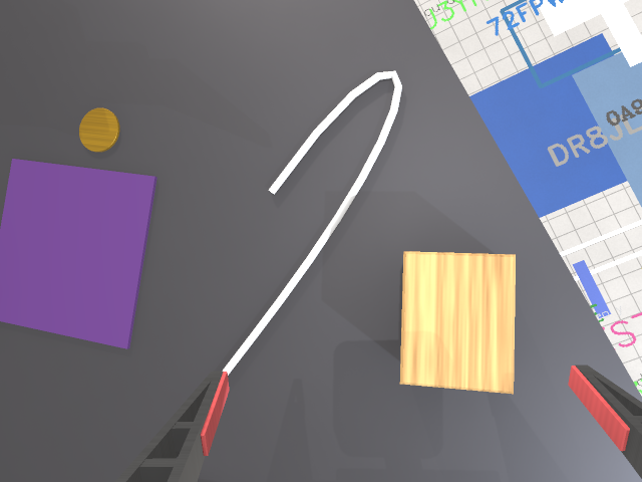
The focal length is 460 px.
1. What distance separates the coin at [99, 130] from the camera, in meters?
0.265
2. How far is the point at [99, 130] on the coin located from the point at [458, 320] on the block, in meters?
0.221
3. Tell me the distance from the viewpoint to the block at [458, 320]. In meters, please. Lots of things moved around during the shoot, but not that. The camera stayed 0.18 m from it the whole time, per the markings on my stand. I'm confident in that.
0.18
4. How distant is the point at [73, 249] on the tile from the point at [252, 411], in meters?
0.136
